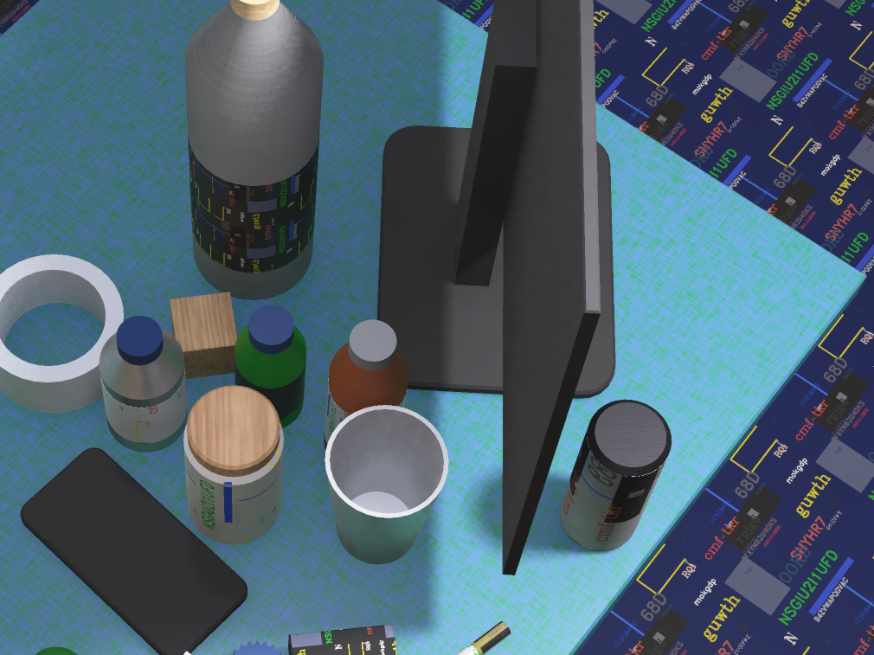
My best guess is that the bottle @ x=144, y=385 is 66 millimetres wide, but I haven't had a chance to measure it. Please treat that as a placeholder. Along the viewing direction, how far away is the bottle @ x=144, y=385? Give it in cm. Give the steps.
Real span ≈ 5.5 cm
Edge pixels: (102, 386), (185, 381)
Apparent span = √((185 − 102)² + (386 − 381)²) = 83 px
Focal length ≈ 2010 px
Distance from the camera = focal length × real span / apparent span = 2010 × 5.5 / 83 = 133.2 cm
